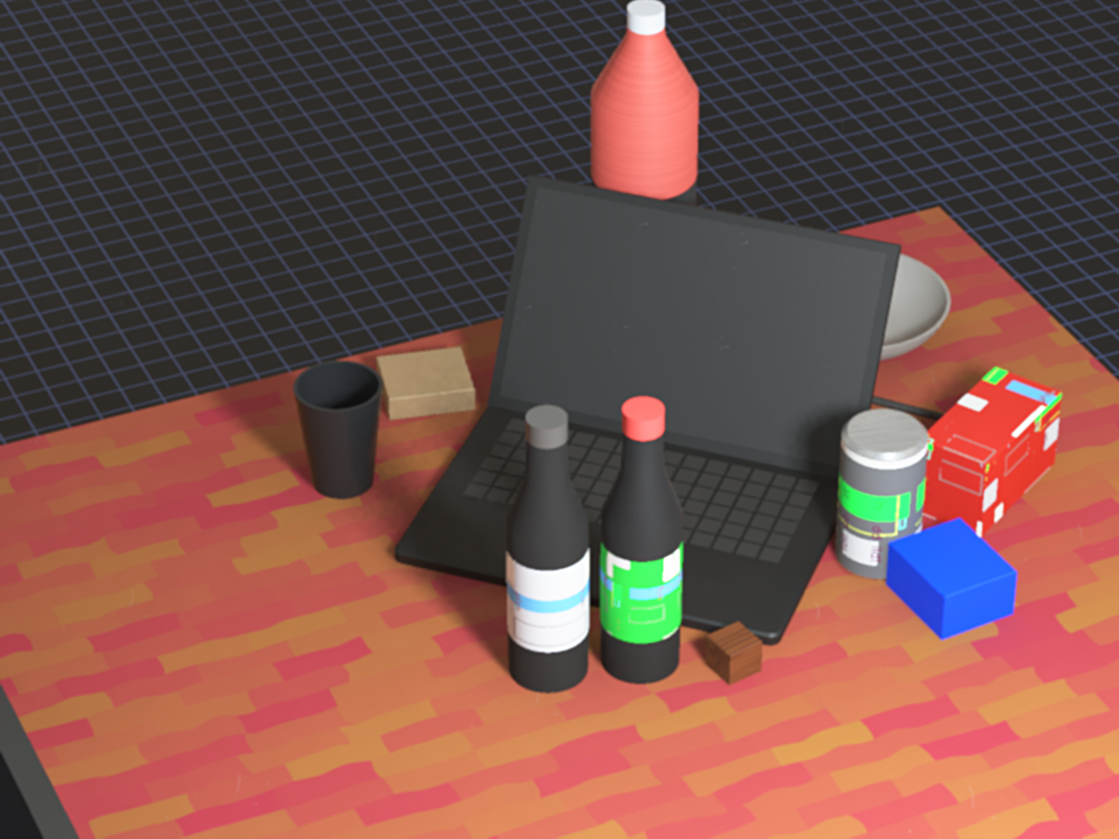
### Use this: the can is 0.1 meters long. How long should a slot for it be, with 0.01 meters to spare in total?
0.11 meters

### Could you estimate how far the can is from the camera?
1.97 meters

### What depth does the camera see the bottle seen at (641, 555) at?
1.88 meters

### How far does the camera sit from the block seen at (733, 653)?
1.92 meters

